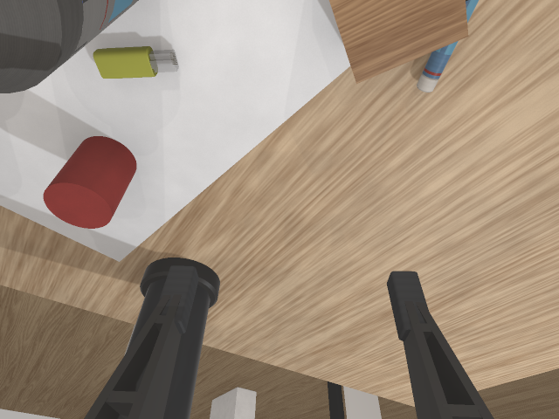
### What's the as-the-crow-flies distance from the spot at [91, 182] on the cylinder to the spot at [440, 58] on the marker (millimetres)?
Somewhere around 243 millimetres.

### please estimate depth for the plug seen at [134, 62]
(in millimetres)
About 214 millimetres.

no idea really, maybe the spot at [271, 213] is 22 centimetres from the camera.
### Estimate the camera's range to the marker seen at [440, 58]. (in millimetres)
210 millimetres or so.

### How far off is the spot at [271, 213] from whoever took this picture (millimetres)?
Depth: 327 millimetres.

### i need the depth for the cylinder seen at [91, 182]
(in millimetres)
Close to 233 millimetres.

